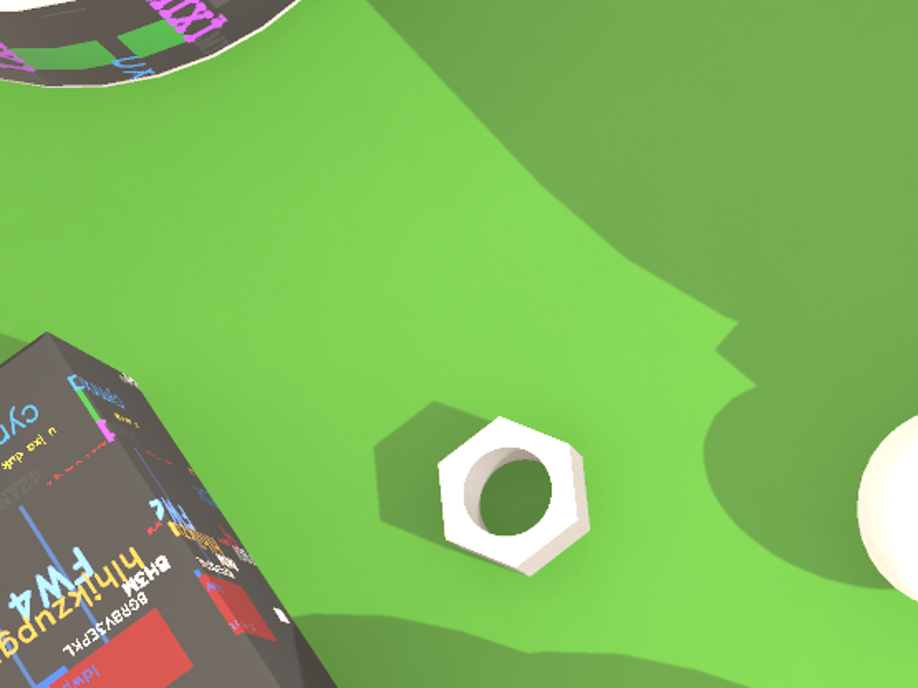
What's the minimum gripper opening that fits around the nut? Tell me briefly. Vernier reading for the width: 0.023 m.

Using the given value, 0.023 m.

